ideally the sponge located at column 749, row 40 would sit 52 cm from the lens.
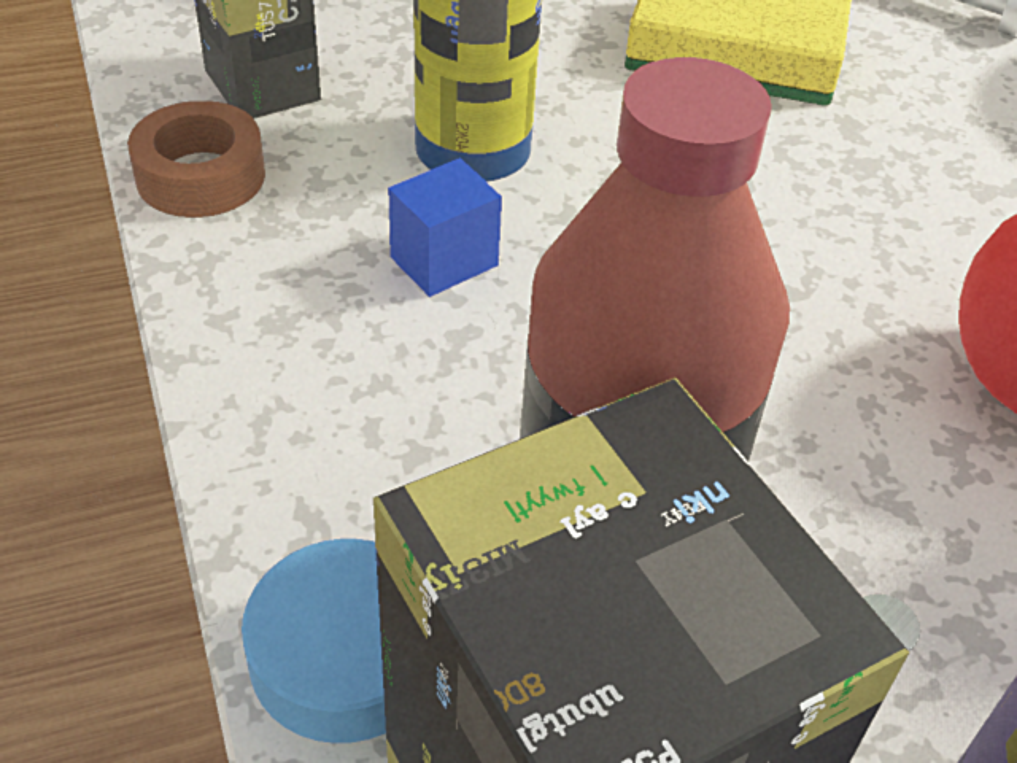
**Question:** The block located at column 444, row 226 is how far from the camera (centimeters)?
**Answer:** About 44.6 cm.

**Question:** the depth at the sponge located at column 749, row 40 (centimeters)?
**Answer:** About 55 cm.

